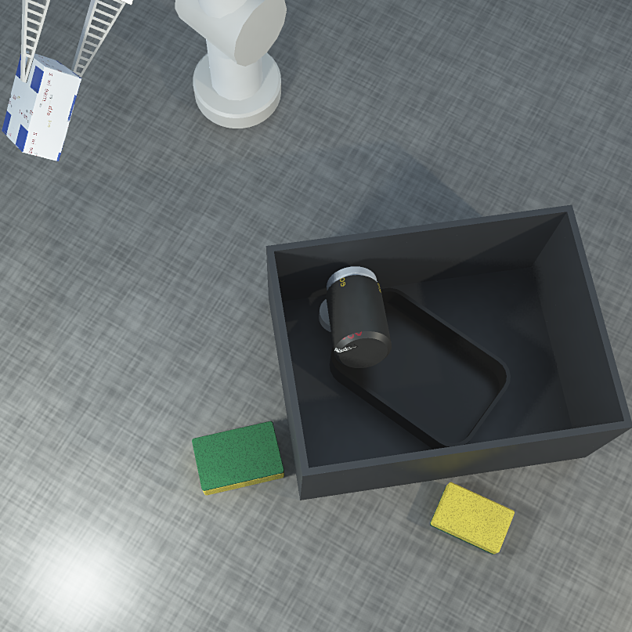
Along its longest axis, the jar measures 13.5 centimetres.
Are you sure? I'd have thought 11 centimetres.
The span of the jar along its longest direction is 13.5 centimetres.
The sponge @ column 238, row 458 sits 113.5 centimetres from the camera.
